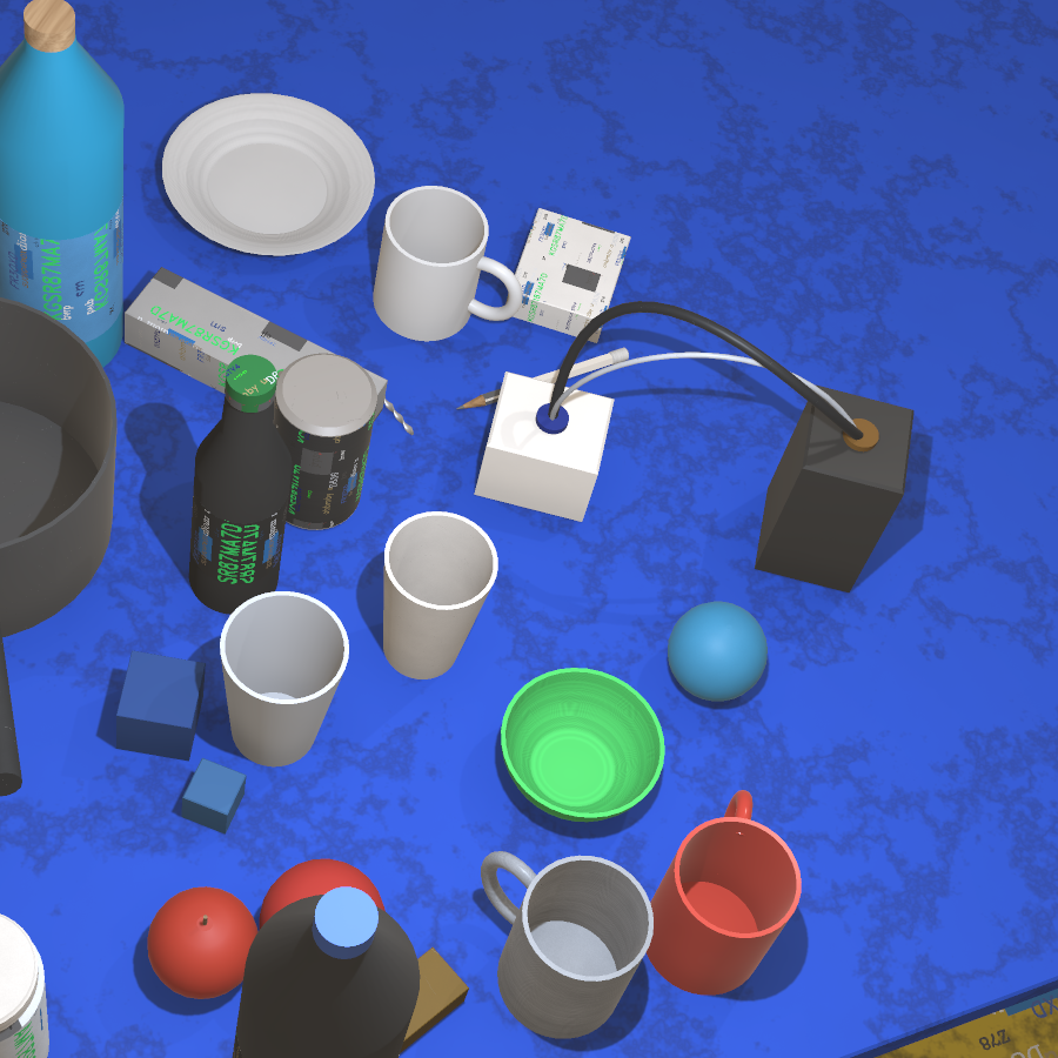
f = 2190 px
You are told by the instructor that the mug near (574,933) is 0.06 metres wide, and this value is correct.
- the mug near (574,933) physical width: 0.06 metres
